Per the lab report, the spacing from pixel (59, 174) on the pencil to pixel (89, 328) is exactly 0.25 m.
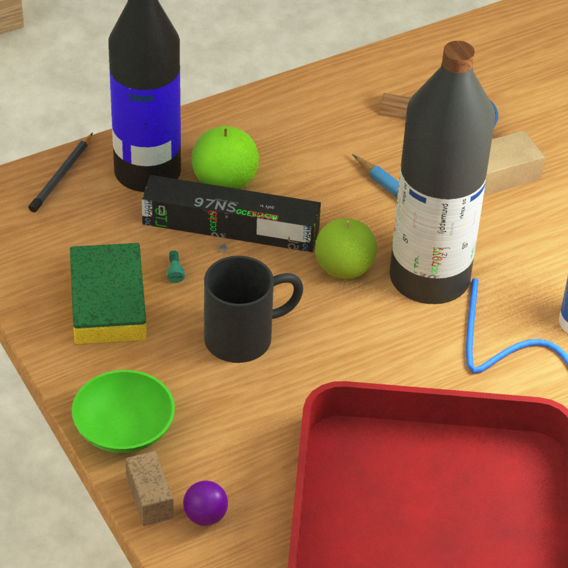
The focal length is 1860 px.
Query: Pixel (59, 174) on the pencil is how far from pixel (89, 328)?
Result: According to the information above, 0.25 m.
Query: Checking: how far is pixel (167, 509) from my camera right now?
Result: 1.76 m.
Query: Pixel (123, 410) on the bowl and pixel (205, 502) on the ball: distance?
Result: 0.17 m
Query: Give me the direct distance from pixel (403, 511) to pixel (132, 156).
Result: It comes to 0.53 m.
